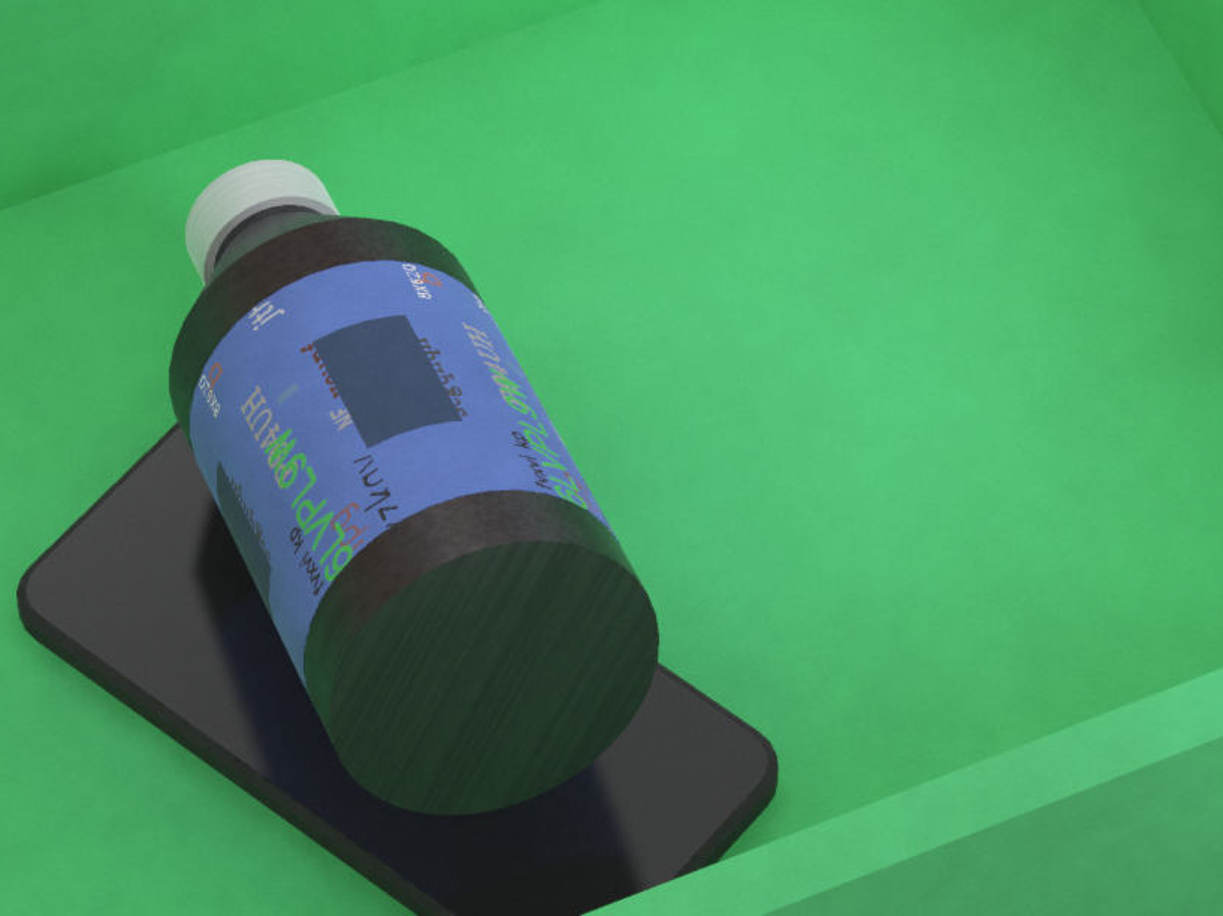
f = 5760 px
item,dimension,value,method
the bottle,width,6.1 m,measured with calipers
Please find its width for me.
It looks closer to 6.1 cm, so I'd double-check that 6.1 m.
